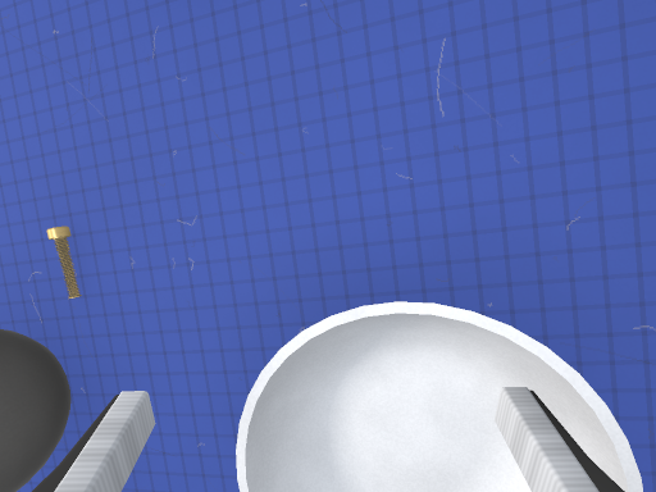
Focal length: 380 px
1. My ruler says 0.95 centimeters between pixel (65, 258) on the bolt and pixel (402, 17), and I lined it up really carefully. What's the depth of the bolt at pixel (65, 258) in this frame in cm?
about 15.6 centimeters
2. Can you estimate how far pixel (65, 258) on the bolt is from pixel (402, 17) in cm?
Roughly 15.6 centimeters. The 0.95 centimeters figure must have the wrong number or unit.
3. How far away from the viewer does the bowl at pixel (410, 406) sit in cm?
about 12.7 centimeters
